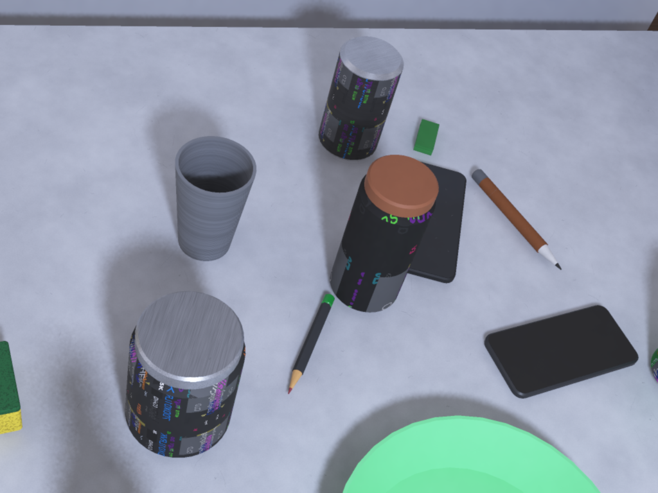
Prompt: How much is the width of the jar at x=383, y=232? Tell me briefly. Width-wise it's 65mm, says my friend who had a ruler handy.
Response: 65mm

